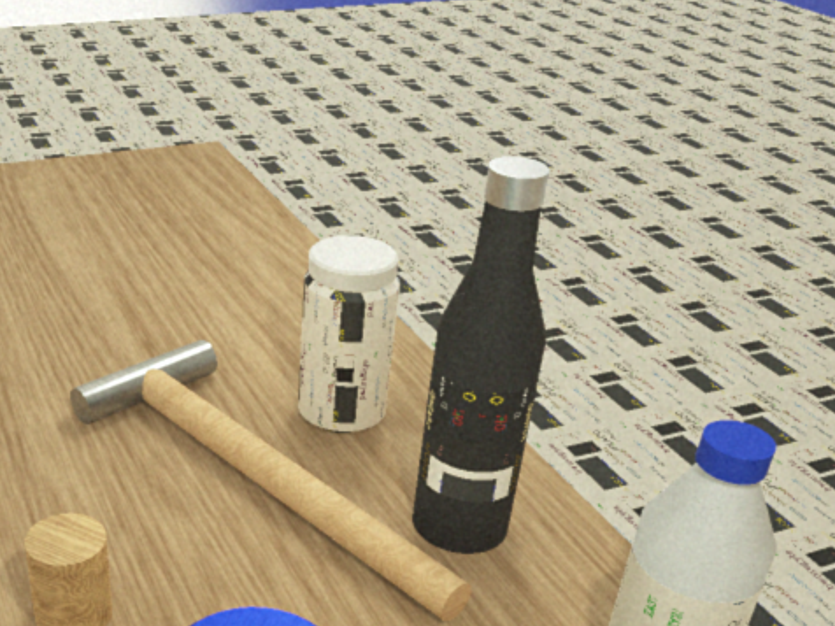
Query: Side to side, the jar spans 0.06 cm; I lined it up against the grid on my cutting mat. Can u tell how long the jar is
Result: approximately 0.13 m
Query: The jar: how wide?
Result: 0.06 cm can't be right. It looks like about 0.06 m.
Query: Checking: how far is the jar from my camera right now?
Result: approximately 0.69 m
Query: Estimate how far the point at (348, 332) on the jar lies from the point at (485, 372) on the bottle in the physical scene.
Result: approximately 0.14 m
